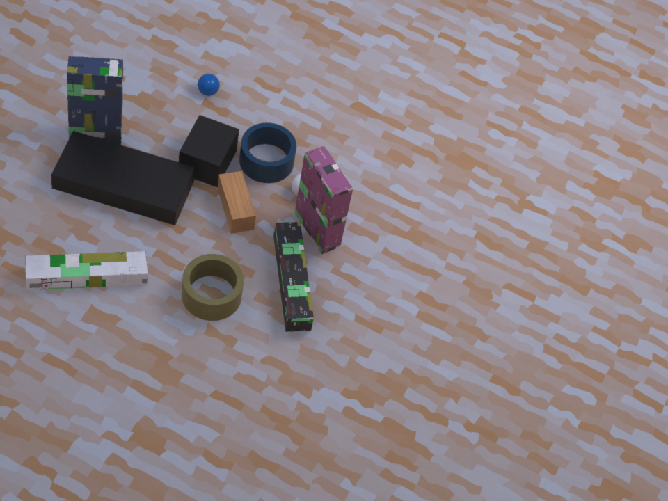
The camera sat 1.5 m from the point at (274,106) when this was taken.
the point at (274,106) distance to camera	1.5 m
